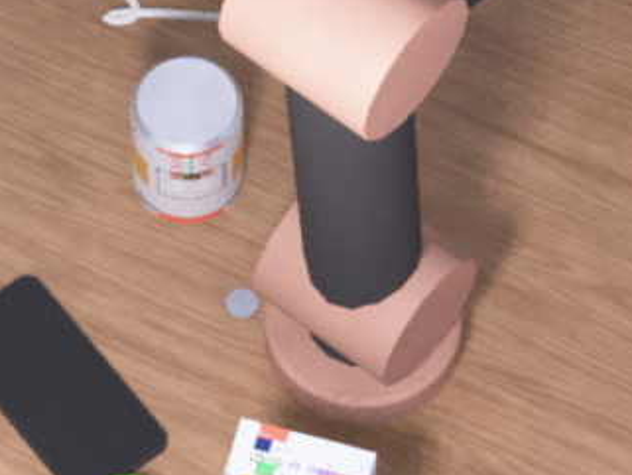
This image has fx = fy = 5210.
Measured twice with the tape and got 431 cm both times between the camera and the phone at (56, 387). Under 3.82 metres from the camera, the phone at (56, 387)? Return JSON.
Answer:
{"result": false}
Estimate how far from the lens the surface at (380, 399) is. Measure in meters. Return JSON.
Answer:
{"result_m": 4.27}
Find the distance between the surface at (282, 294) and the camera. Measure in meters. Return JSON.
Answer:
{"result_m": 4.22}
